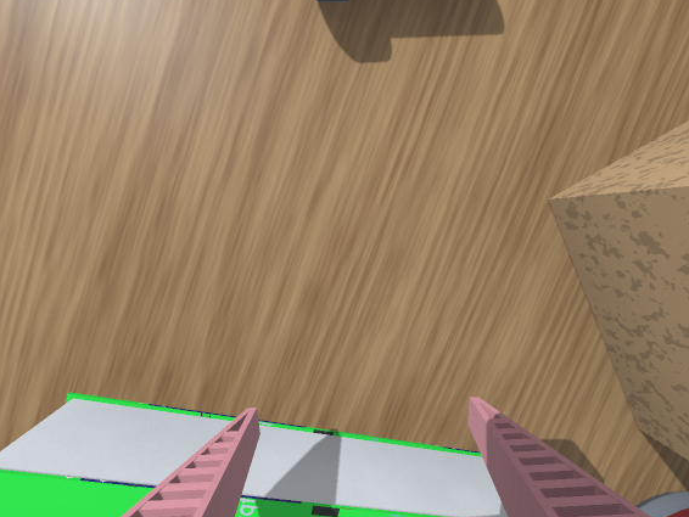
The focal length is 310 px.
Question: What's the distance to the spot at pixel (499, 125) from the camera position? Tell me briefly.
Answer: Maybe 120 mm.

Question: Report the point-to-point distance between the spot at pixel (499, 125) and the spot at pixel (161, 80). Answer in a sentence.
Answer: It's about 122 mm.

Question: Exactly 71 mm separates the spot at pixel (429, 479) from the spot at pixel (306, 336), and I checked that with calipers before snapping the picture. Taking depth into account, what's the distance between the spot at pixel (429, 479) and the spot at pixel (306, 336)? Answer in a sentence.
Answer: The answer is 71 mm.

